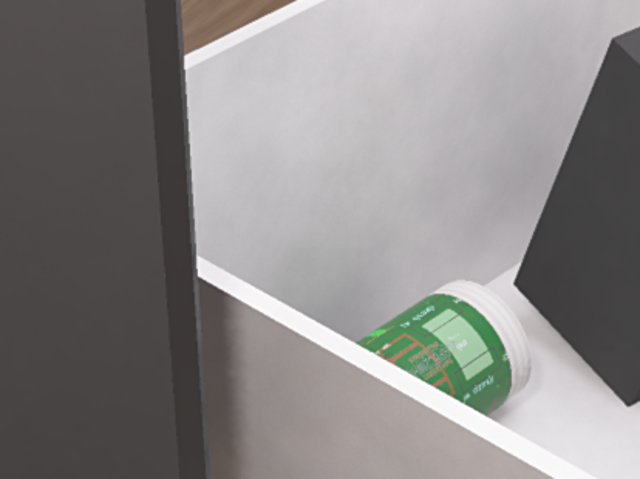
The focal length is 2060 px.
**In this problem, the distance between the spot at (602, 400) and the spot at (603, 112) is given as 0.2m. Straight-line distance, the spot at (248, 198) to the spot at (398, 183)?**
0.139m

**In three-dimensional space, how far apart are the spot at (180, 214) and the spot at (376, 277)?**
0.512m

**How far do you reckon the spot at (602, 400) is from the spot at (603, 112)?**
0.2m

